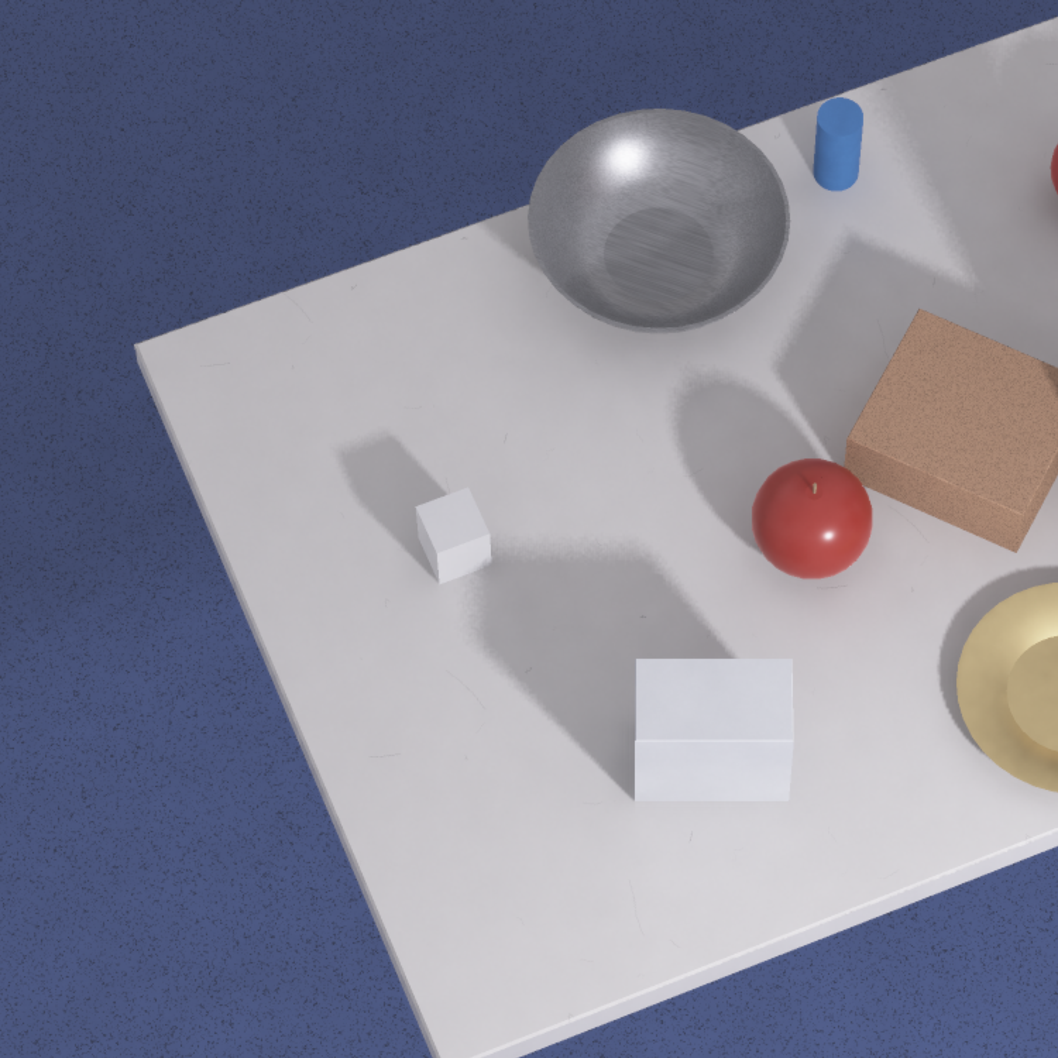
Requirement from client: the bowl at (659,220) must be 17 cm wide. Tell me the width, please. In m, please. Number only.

0.19

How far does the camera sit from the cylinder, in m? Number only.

3

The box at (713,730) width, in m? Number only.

0.1

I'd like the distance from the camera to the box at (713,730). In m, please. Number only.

2.75

